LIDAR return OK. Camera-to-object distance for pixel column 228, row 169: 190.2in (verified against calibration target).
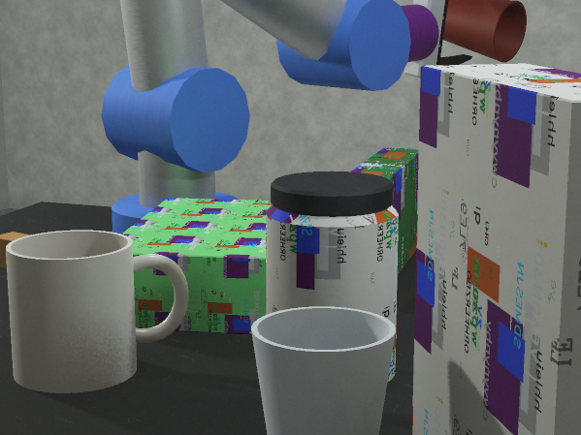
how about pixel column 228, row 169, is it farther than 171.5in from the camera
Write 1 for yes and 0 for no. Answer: 1
